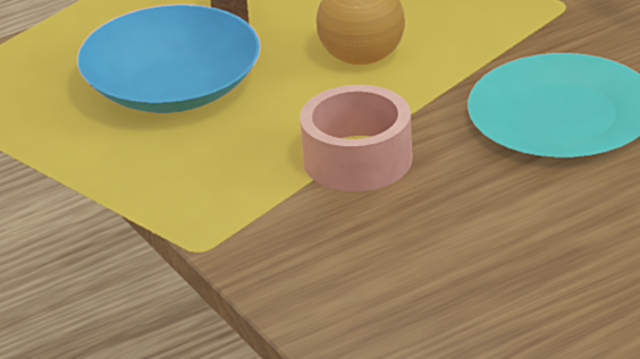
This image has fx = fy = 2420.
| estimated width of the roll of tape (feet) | 0.3 |
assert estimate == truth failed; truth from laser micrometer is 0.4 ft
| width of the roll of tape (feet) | 0.4 |
